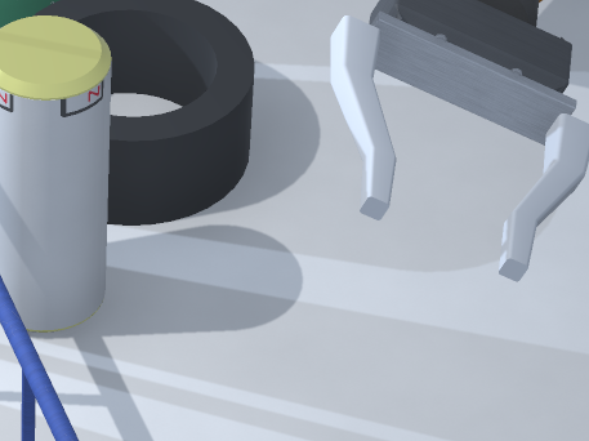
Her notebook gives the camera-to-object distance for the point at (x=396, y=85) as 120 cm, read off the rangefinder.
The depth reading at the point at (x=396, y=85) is 120 cm.
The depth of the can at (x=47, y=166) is 105 cm.
